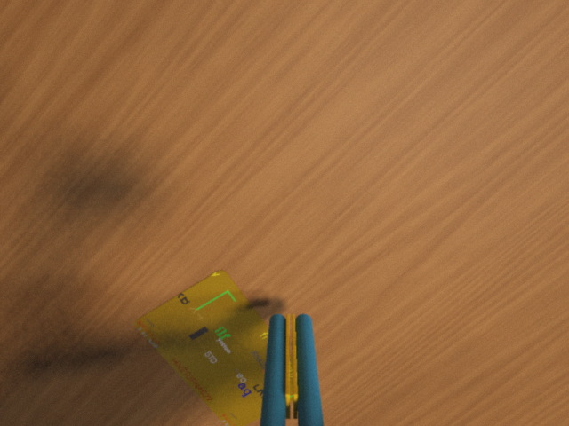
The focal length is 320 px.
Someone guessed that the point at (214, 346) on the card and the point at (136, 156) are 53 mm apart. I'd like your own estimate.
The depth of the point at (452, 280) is 159 mm.
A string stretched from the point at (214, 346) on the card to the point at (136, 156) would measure 100 mm.
